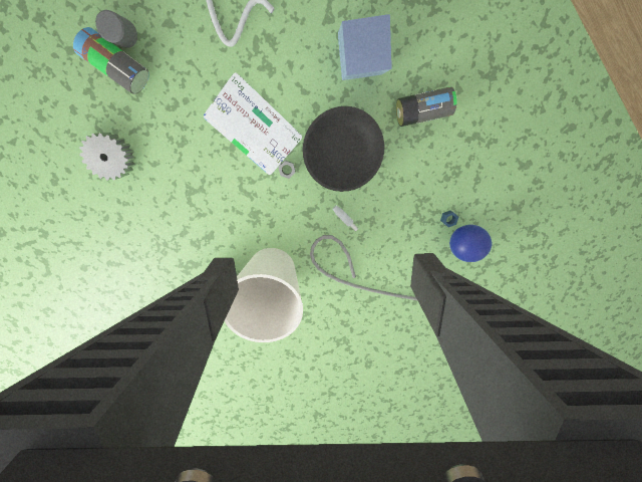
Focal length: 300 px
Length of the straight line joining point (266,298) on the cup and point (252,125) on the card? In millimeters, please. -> 192 mm.
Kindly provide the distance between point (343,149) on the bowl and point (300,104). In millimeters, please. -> 61 mm.
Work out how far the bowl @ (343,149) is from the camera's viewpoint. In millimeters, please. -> 308 mm.
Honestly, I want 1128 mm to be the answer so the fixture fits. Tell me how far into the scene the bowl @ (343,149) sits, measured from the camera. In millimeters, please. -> 308 mm.
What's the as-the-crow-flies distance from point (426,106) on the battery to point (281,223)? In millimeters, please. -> 189 mm.
